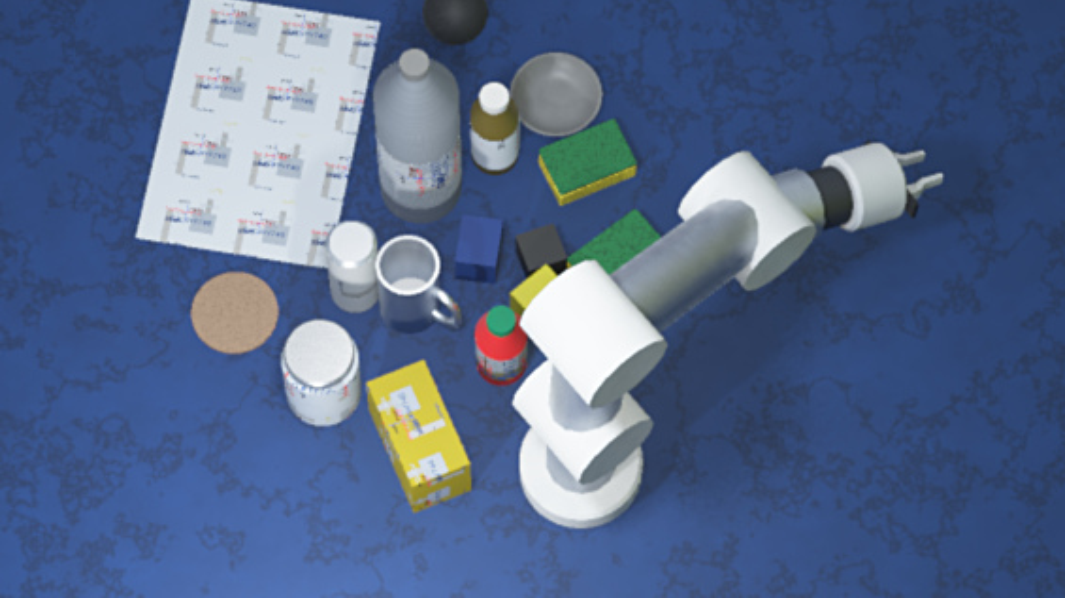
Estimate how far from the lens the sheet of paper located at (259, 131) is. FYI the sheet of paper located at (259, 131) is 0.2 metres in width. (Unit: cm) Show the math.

True size: about 20.0 cm, as given
Opposite edges: (166, 111), (351, 149)
Apparent size = sqrt((351 - 166)^2 + (149 - 111)^2) = 189 px
Focal length: about 4060 px
Depth = focal length * true size / apparent size = 4060 * 20.0 / 189 = 429.6 cm
